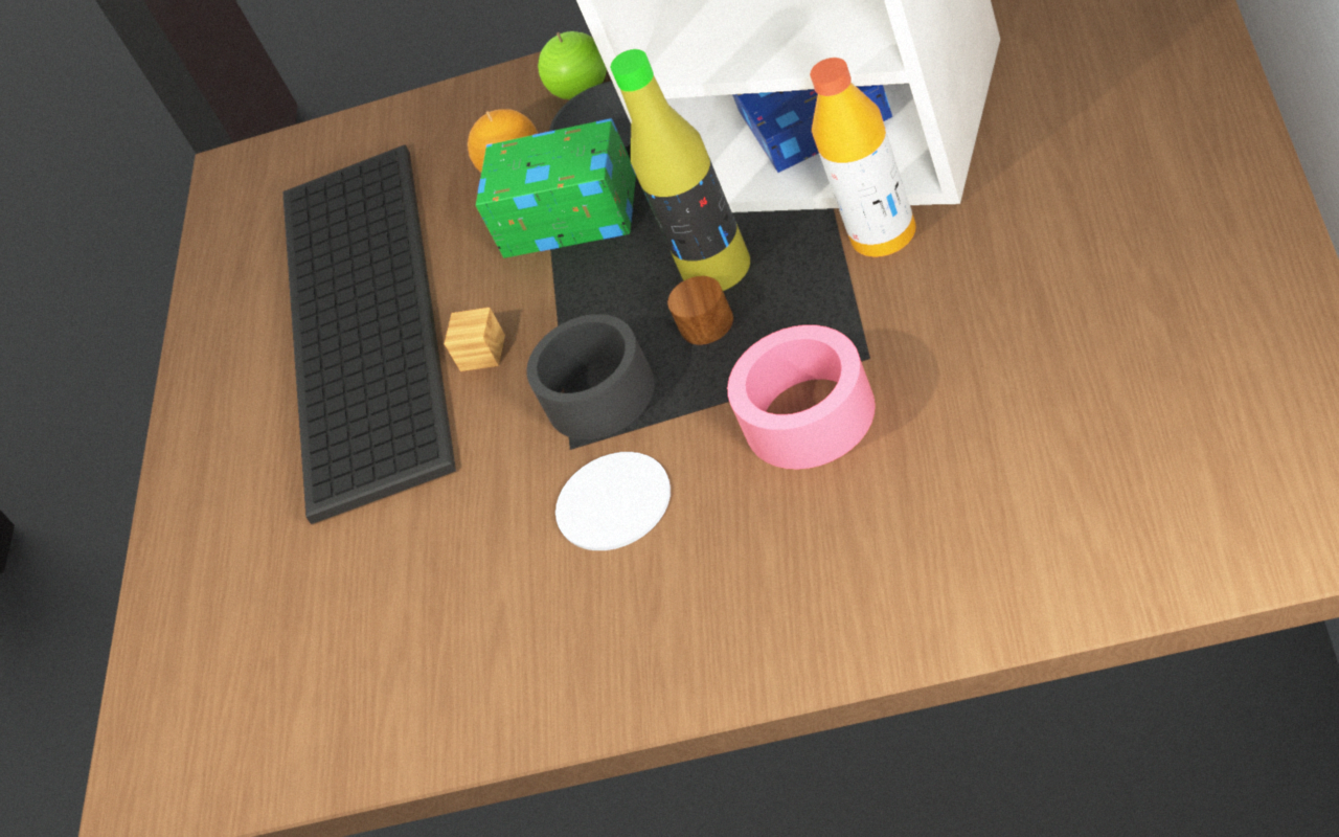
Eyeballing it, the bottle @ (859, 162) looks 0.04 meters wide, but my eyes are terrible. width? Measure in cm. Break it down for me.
Distance from the camera ≈ 159.8 cm
Edges: (825, 167), (890, 145)
Span in pixels = √((890 - 825)² + (167 - 145)²) = 69 px
Focal length ≈ 2020 px
Physical span = distance from the camera × span in pixels / focal length = 159.8 × 69 / 2020 = 5.5 cm
